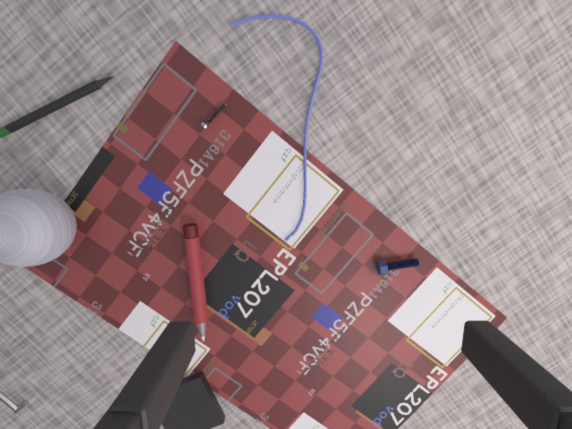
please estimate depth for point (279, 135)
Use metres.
About 0.285 m from the camera.

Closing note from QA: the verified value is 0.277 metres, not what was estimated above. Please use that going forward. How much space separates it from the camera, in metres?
The camera is 0.277 m from point (279, 135).

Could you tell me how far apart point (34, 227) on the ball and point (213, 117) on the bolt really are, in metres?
0.164 m

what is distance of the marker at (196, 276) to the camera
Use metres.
It's 0.285 m away.

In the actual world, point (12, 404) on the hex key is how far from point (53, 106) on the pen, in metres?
It comes to 0.31 m.

